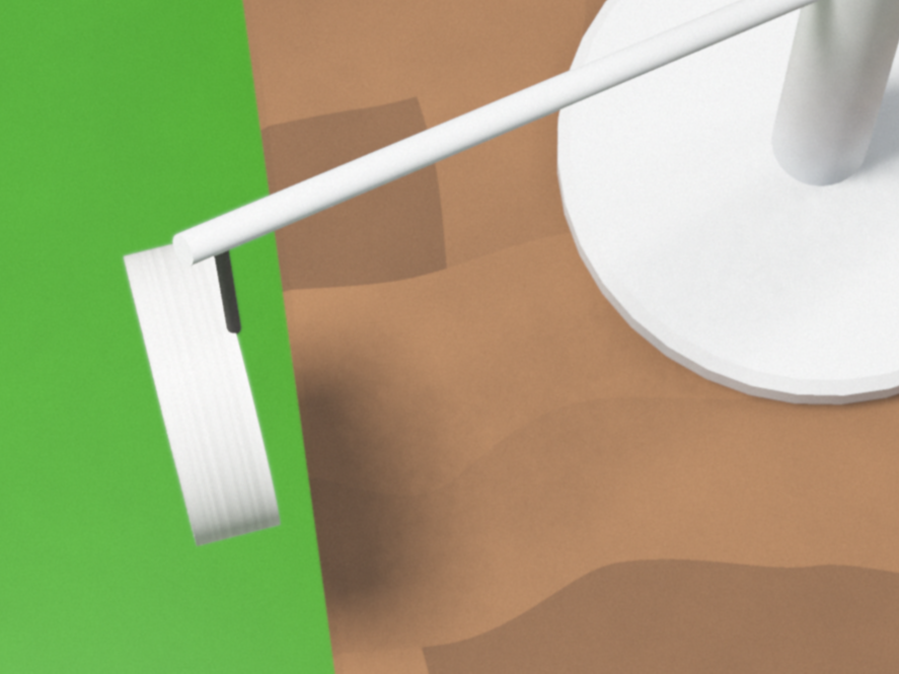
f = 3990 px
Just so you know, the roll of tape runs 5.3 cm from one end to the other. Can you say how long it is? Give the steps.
Actual size = 5.3 cm (given)
Answer: 5.3 cm
